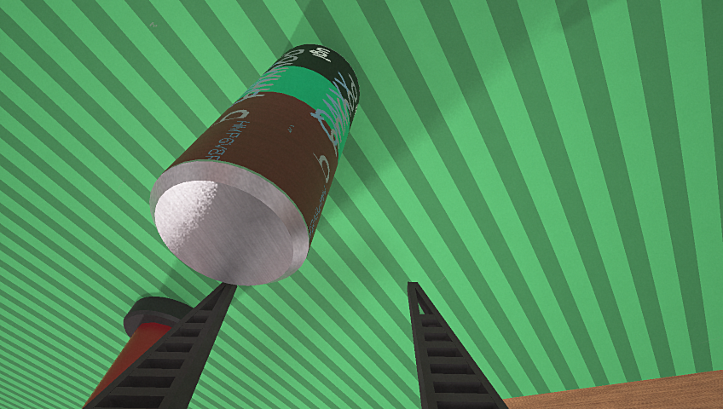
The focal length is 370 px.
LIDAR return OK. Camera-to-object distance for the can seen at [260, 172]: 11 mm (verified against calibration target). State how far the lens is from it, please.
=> That 11 mm doesn't fit this picture. I'd estimate 10.7 centimetres.
